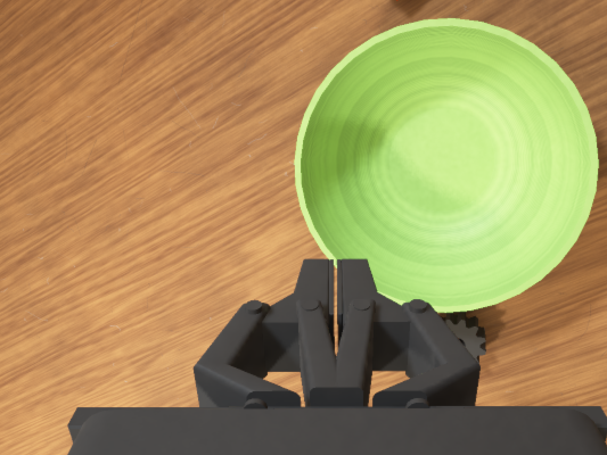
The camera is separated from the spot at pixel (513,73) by 24.2 centimeters.
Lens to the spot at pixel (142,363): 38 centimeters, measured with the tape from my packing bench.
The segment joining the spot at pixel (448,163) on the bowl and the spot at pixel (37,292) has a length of 29.6 centimeters.
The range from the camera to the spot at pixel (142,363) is 38 centimeters.
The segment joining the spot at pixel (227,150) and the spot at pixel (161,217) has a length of 6.4 centimeters.
